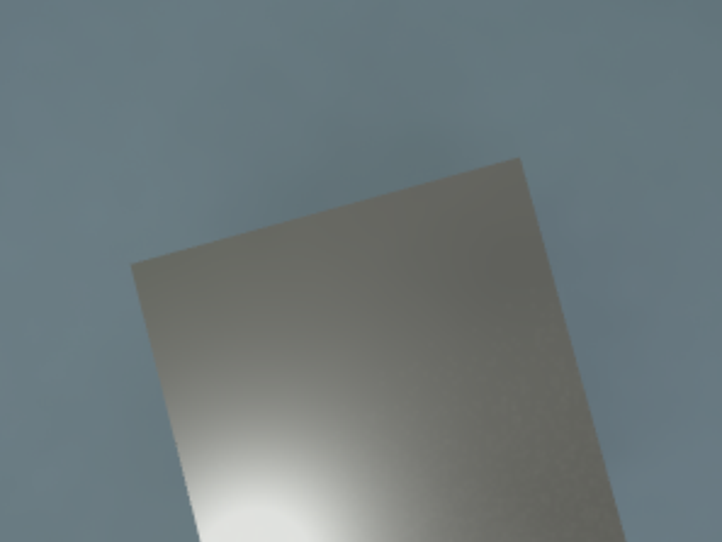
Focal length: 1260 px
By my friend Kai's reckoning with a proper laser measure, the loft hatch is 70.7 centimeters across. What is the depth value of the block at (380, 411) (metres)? 0.168 m
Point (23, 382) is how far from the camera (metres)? 0.23 m
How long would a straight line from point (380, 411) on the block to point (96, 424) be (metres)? 0.079 m
